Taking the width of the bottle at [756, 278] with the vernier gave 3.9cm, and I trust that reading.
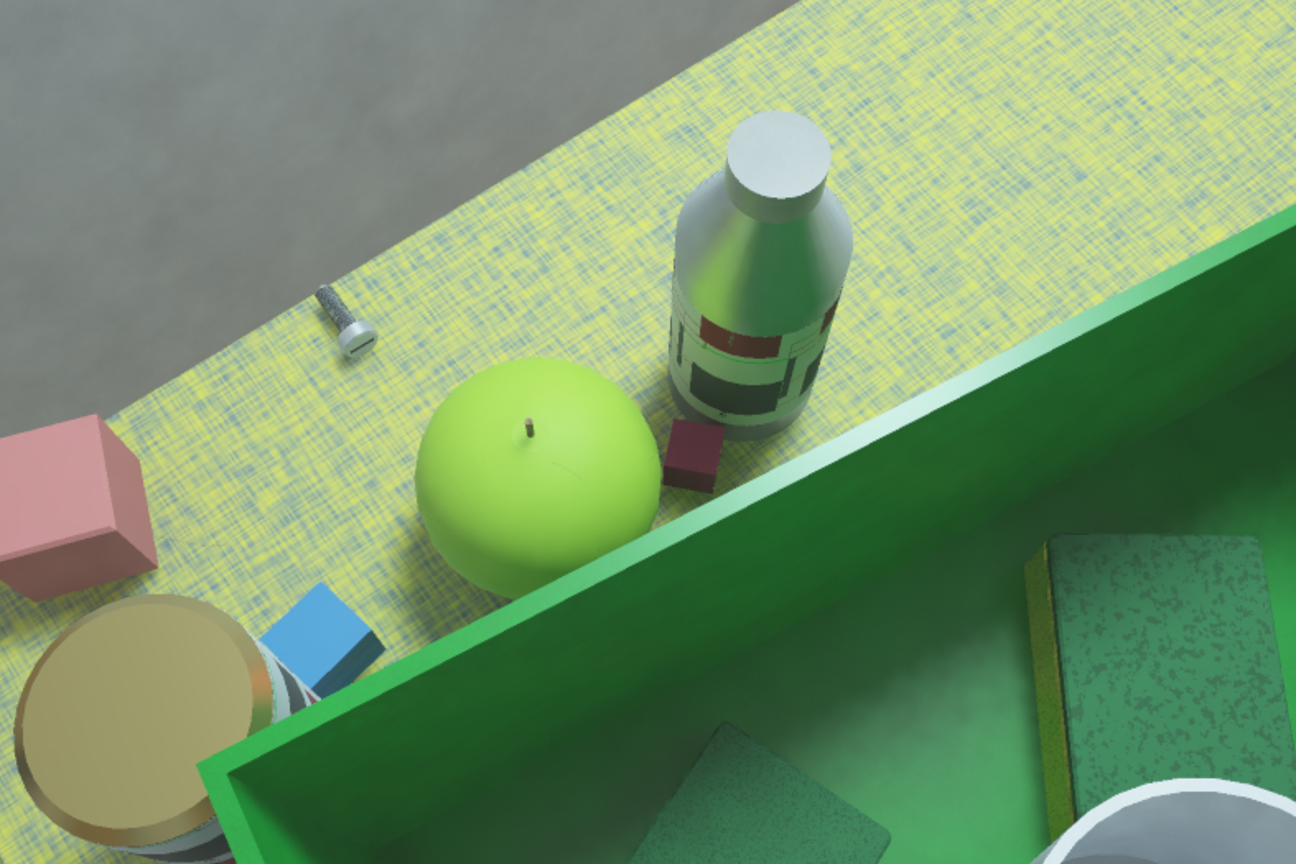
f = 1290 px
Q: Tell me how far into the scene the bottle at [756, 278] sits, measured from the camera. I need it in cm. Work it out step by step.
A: Actual size ≈ 3.9 cm, as given
Opposite edges: (673, 251), (838, 298)
Size in the image = √((838 - 673)² + (298 - 251)²) = 172 px
Depth = focal length · actual size / size in the image = 1290 · 3.9 / 172 = 29.2 cm
